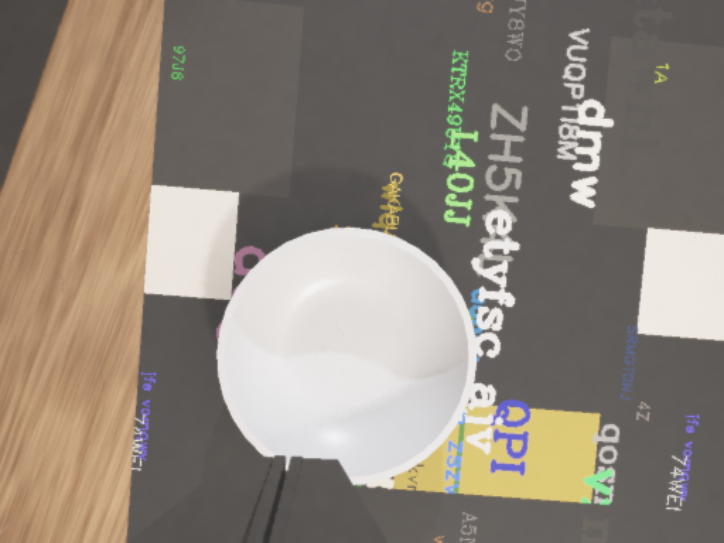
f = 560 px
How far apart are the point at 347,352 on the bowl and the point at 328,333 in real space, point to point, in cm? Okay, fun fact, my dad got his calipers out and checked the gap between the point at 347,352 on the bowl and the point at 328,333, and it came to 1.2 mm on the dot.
1.2 mm can't be right. It looks like about 1.2 centimeters.
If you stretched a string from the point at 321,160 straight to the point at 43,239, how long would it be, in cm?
approximately 12.4 centimeters
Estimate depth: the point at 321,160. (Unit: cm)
approximately 23.8 centimeters
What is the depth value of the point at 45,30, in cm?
approximately 105.5 centimeters
